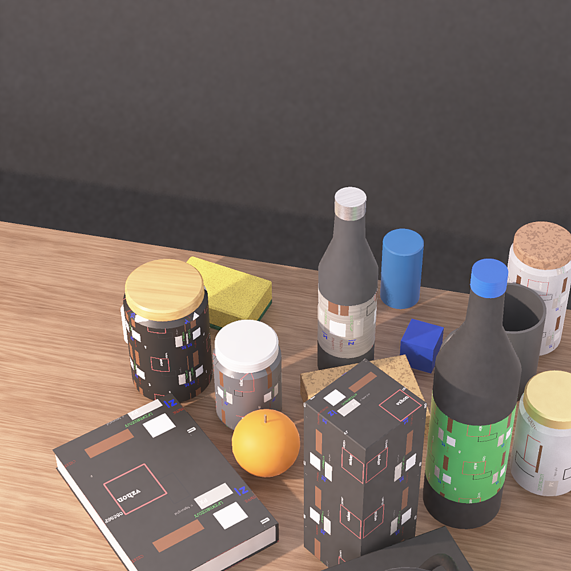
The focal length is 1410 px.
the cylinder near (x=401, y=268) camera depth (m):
1.52
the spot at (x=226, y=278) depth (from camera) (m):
1.55
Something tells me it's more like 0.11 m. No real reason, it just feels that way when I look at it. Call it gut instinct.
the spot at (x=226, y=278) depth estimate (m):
1.55
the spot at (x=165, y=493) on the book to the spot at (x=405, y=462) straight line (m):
0.25
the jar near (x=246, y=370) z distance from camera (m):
1.37
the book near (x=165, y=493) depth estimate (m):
1.34
